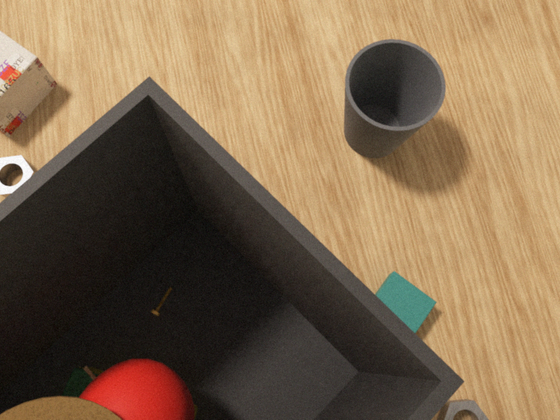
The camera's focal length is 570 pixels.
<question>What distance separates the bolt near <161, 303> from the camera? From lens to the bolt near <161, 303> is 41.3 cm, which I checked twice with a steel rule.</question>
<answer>41.3 cm</answer>
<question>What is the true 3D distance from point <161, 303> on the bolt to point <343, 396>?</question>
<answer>14.5 cm</answer>
